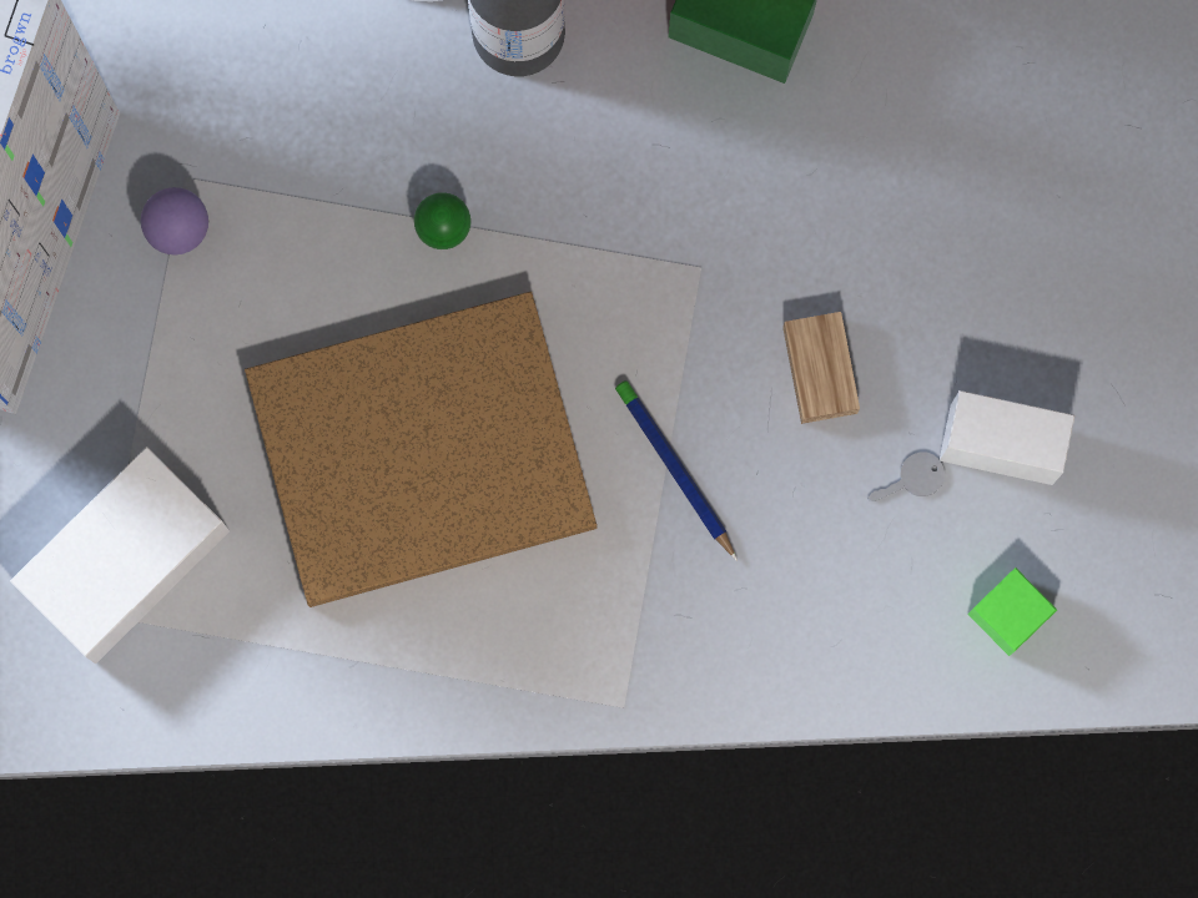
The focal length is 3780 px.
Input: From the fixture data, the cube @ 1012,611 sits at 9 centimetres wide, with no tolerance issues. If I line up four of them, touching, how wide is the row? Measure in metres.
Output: 0.36 m.
